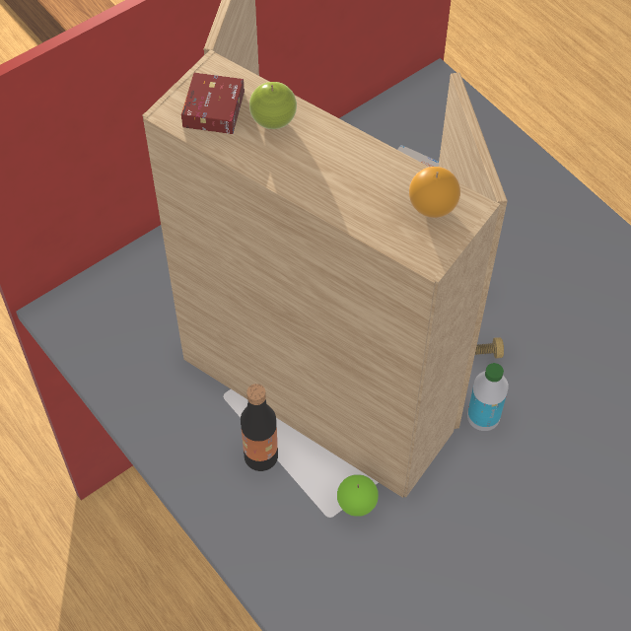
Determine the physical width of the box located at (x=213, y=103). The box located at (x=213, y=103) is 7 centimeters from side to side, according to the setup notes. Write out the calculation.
True size ≈ 7.0 cm (your figure)
There's nothing to calculate: the width is 7.0 cm.
